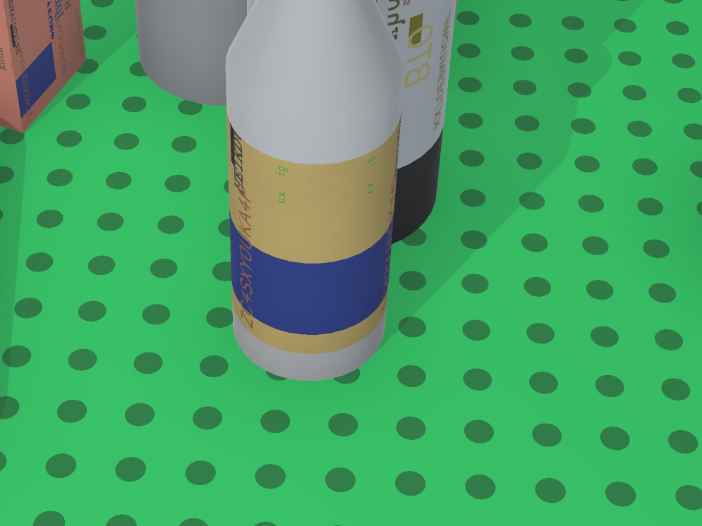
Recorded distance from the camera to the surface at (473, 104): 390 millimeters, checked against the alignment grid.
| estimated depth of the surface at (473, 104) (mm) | 390 |
